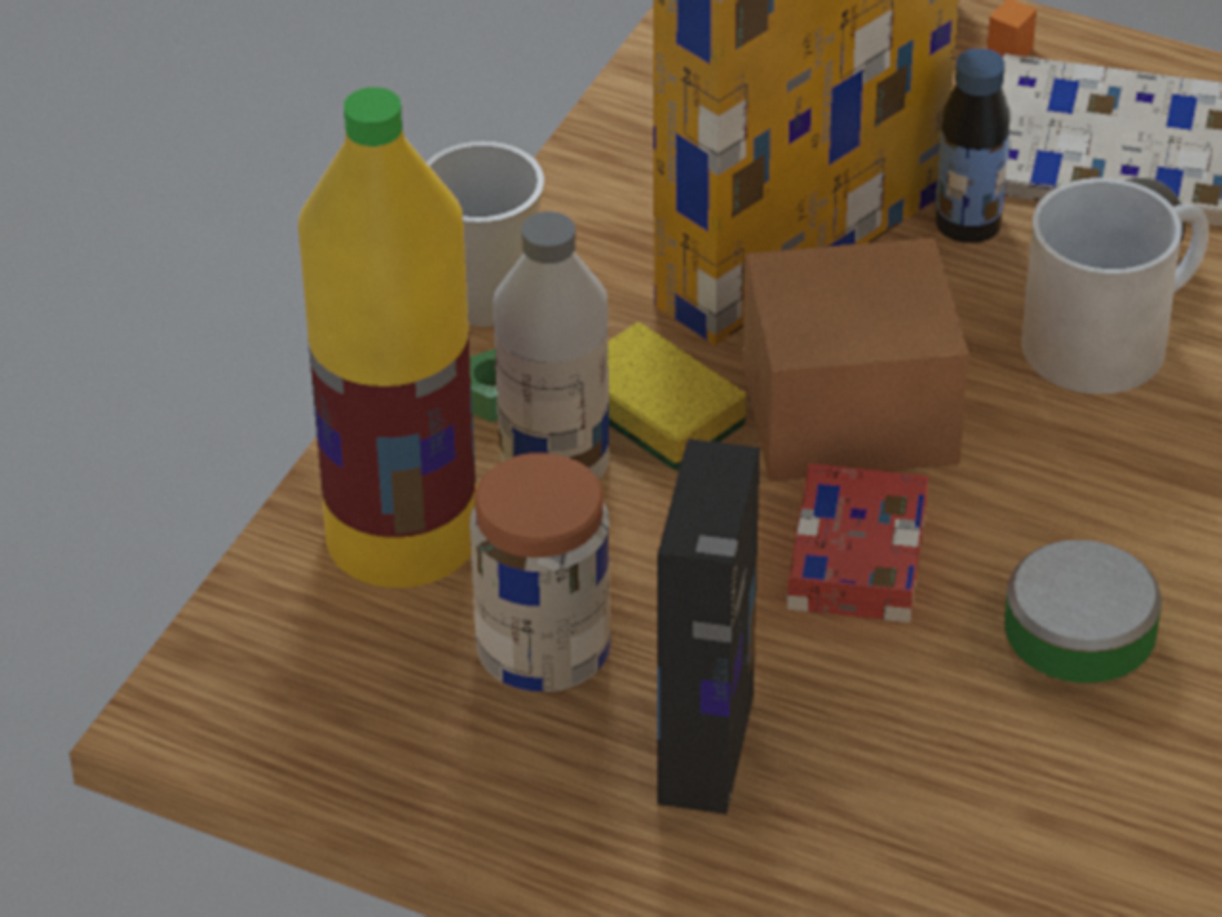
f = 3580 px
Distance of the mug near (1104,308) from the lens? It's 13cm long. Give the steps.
Physical size = 13.0 cm (your figure)
Edge pixels: (1061, 386), (1137, 186)
Size in the image = sqrt((1137 - 1061)^2 + (386 - 186)^2) = 214 px
Distance = focal length * physical size / size in the image = 3580 * 13.0 / 214 = 217.5 cm
